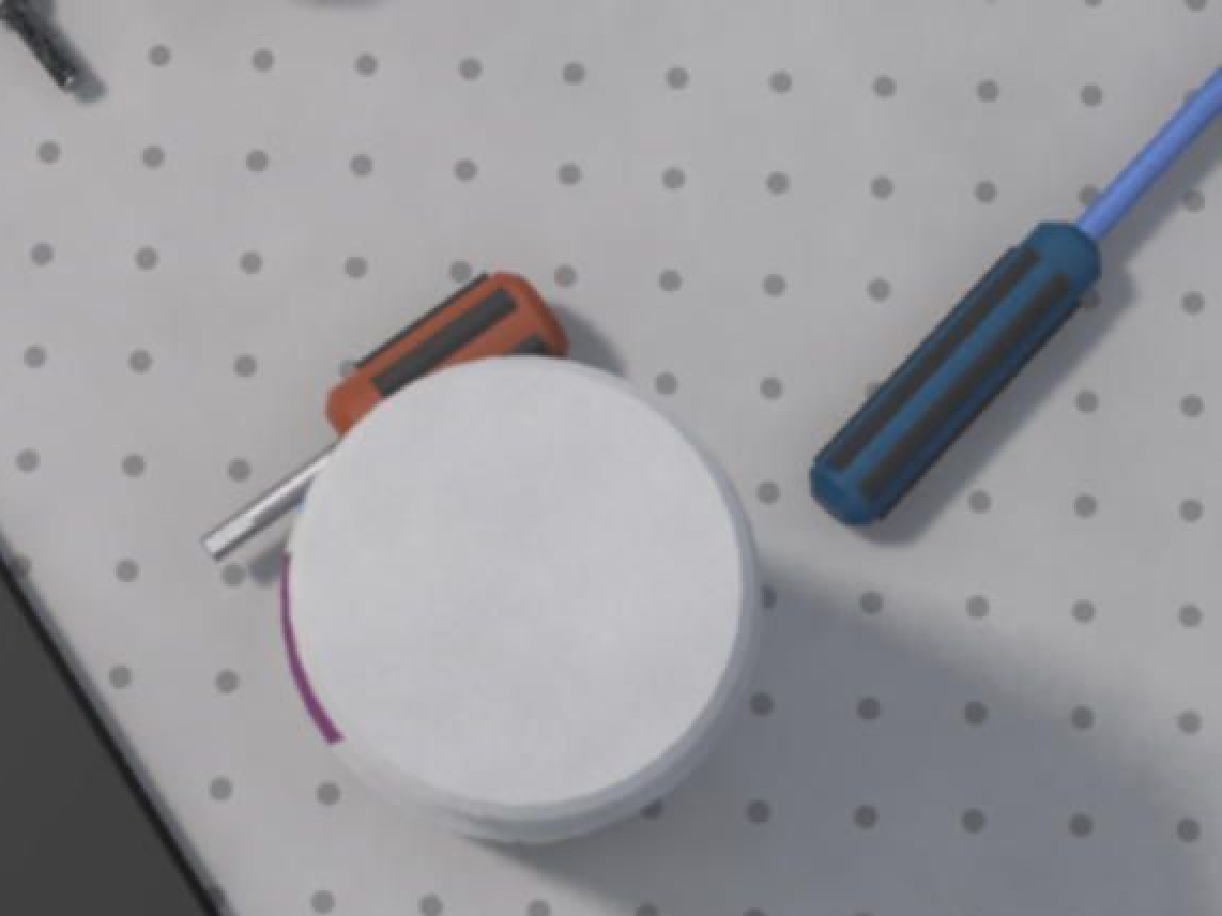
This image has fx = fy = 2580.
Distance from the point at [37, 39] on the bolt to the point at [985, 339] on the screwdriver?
19.1 cm.
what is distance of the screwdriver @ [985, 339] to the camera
48.3 cm.
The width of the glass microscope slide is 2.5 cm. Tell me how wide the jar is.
6.9 cm.
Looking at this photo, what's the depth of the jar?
35.4 cm.
